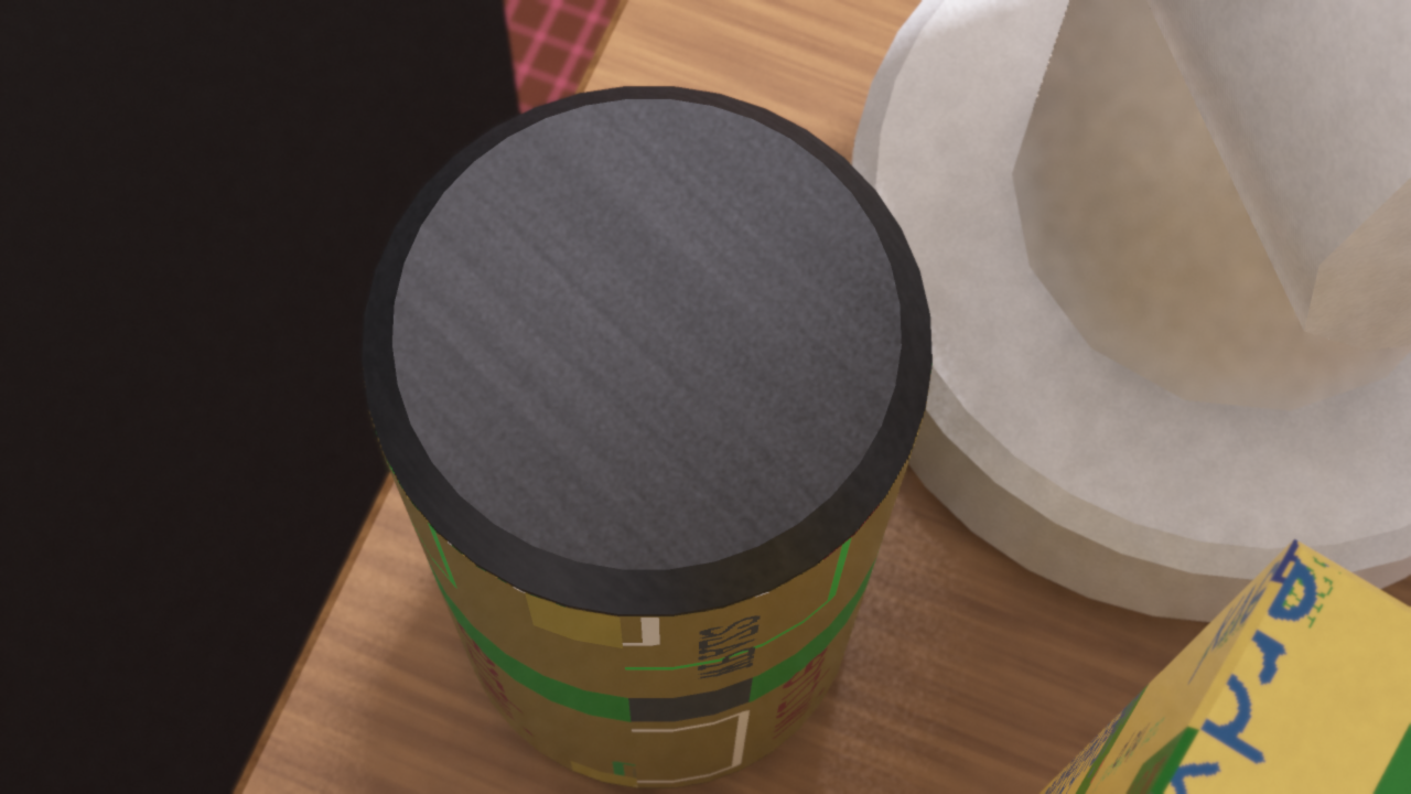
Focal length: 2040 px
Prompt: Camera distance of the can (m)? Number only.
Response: 0.228

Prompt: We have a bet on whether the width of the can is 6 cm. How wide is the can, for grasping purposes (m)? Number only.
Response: 0.064

